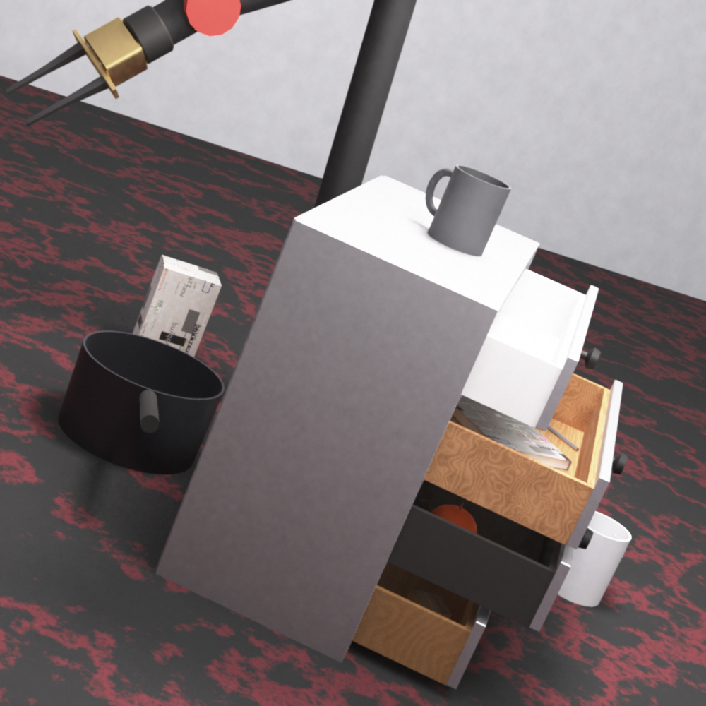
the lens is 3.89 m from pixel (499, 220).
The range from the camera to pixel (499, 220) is 3.89 m.
